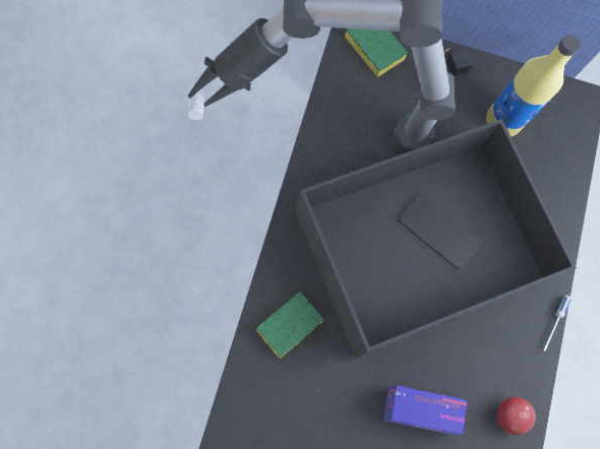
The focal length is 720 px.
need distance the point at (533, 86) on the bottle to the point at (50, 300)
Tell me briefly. Around 4.7 feet, point to point.
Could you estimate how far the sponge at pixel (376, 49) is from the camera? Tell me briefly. The camera is 4.7 feet from the sponge at pixel (376, 49).
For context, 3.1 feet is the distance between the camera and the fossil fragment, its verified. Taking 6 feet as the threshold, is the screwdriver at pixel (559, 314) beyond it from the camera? no
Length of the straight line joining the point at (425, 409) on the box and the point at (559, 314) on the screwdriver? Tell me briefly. I'd say 1.1 feet.
